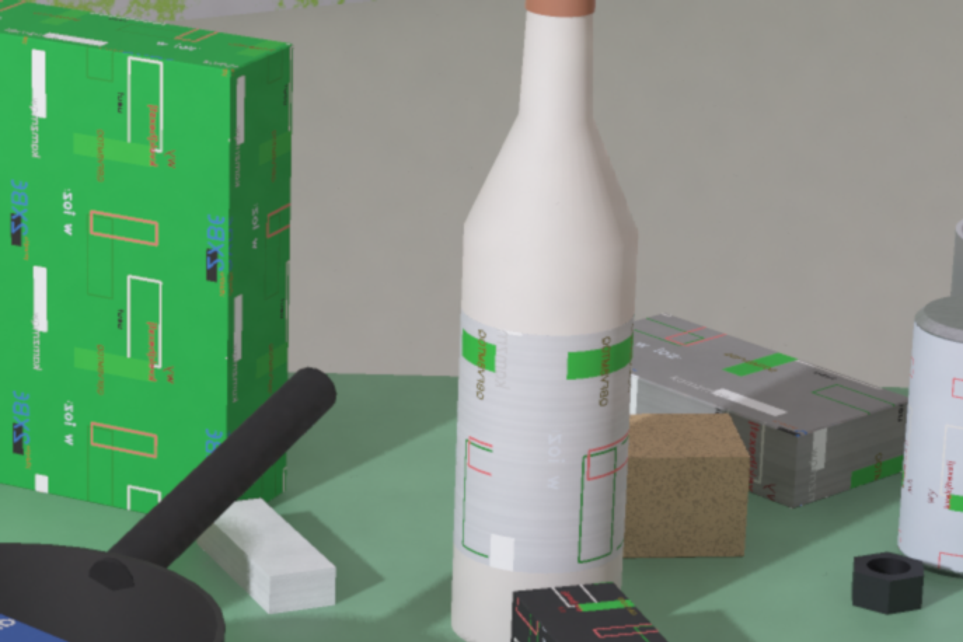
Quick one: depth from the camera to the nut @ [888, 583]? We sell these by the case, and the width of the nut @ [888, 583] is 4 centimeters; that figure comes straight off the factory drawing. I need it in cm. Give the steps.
True span ≈ 4.0 cm (as stated)
Edge pixels: (853, 580), (923, 585)
Span in pixels = sqrt((923 - 853)^2 + (585 - 580)^2) = 70 px
Focal length ≈ 3870 px
Depth = focal length * true span / span in pixels = 3870 * 4.0 / 70 = 221.1 cm
